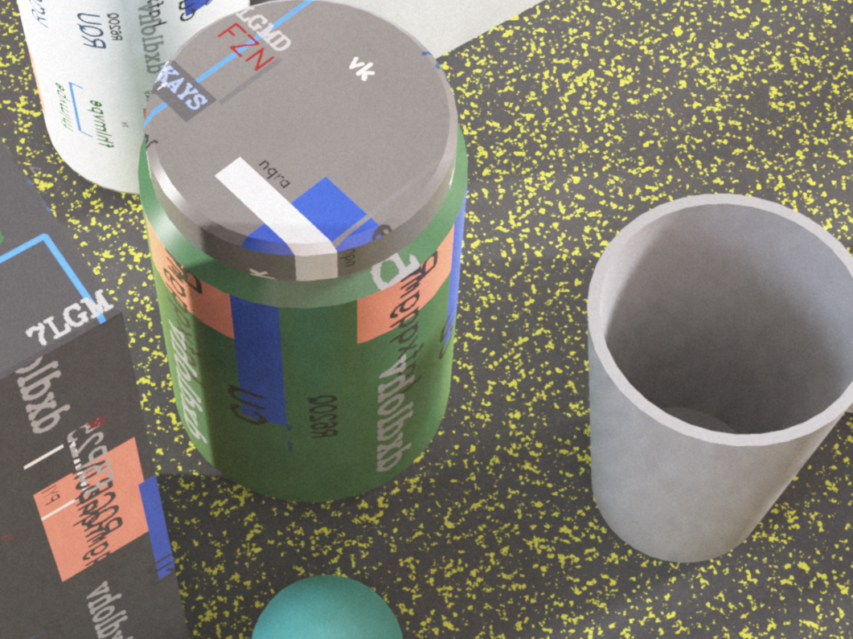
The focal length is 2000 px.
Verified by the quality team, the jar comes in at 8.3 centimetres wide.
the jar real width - 8.3 centimetres
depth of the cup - 58.8 centimetres
